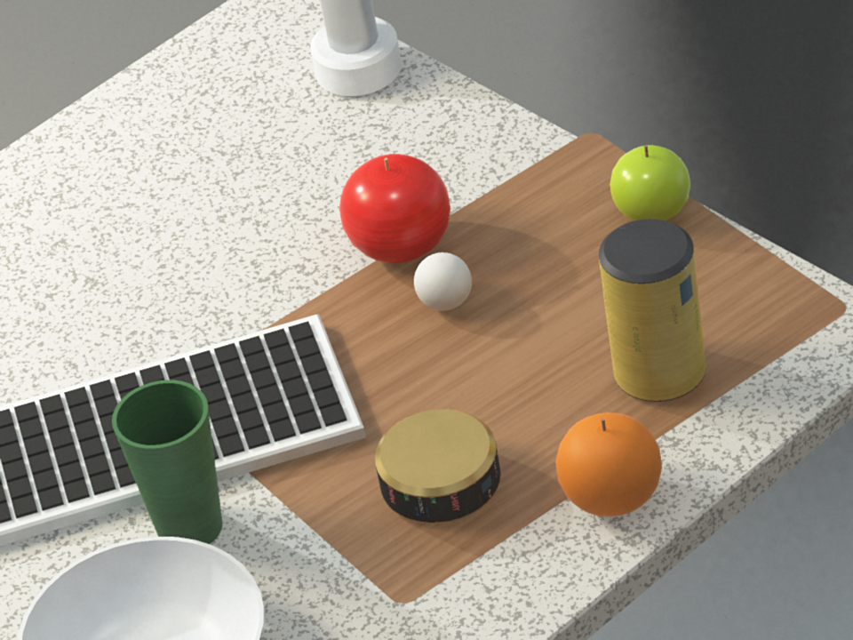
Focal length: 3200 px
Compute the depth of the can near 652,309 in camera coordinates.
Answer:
2.21 metres
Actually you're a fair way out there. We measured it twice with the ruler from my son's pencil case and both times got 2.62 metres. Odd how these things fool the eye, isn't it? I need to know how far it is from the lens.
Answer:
2.62 metres
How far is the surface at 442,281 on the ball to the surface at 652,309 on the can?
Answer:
0.24 metres
